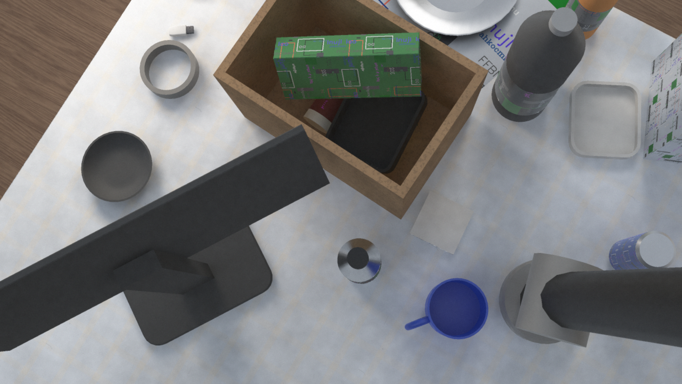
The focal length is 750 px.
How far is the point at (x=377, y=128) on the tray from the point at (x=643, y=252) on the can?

approximately 16.3 in

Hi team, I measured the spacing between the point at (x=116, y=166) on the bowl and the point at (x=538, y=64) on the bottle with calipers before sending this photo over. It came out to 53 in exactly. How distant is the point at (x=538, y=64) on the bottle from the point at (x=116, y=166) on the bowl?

53 in

